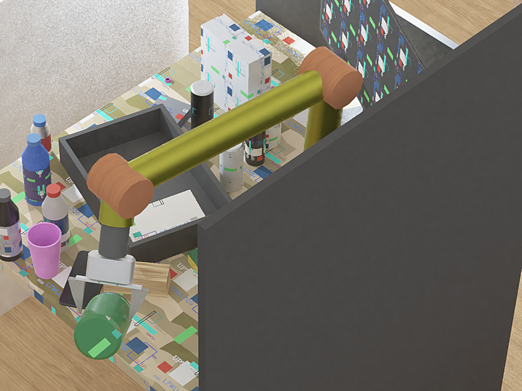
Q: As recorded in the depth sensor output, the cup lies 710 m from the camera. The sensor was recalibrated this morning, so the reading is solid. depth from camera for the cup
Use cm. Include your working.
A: 710 m can't be right, so I'll go by the picture.
Actual size ~ 6.4 cm
Opposite edges: (29, 250), (60, 250)
Apparent size = 60 - 29 = 31 px
Focal length ~ 1890 px
Distance from the camera = focal length * actual size / apparent size = 1890 * 6.4 / 31 = 390.2 cm
